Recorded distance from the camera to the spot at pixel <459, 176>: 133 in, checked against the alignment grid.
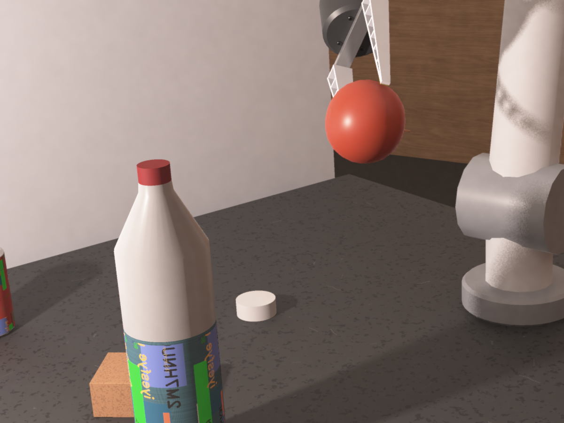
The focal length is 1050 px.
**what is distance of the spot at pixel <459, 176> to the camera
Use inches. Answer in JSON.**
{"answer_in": 133}

